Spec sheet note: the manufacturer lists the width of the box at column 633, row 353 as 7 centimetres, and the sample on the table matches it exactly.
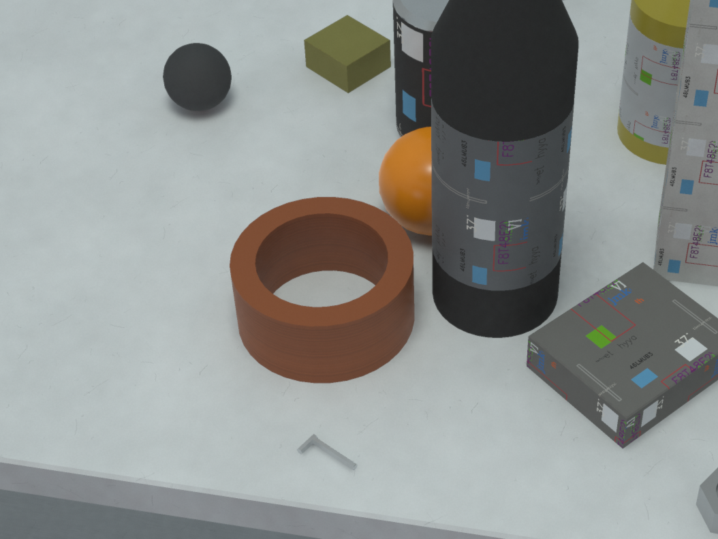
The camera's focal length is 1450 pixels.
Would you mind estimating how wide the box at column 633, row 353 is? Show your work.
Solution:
Actual span = 7.0 cm (your figure)
There's nothing to calculate: the width is 7.0 cm.
